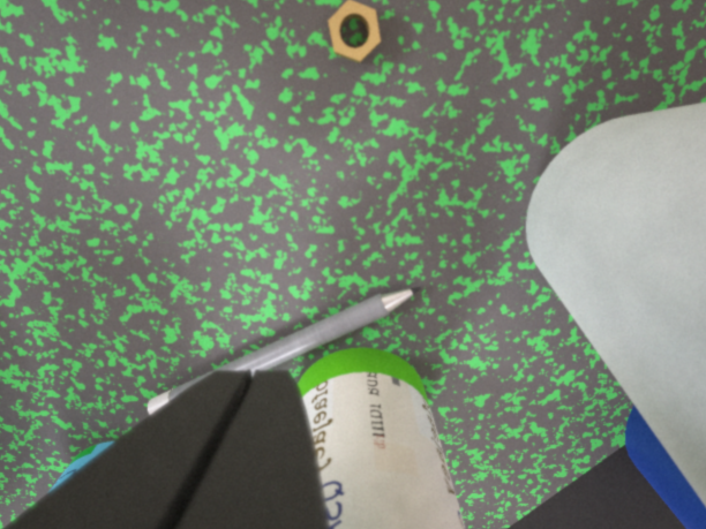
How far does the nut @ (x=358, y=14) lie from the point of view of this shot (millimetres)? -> 102
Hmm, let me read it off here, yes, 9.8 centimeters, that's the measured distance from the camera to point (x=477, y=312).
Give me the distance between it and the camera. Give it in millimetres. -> 98
